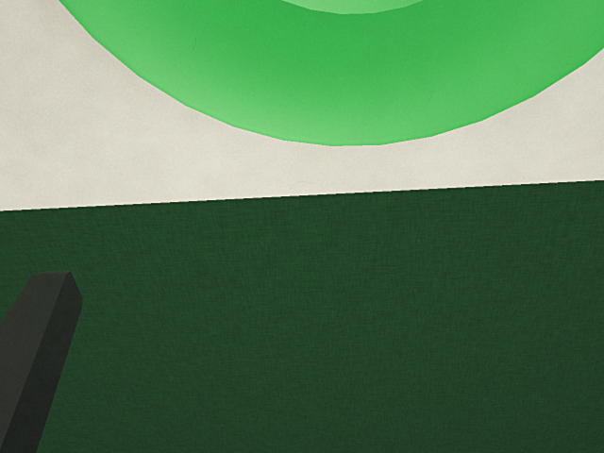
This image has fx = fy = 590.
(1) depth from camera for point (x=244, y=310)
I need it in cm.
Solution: Approx. 175 cm.
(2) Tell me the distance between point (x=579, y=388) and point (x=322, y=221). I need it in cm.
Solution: Approx. 117 cm.
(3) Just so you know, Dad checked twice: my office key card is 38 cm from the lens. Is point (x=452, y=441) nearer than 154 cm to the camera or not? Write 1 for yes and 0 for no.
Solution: 0
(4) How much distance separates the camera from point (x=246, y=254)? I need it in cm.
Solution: Approx. 159 cm.
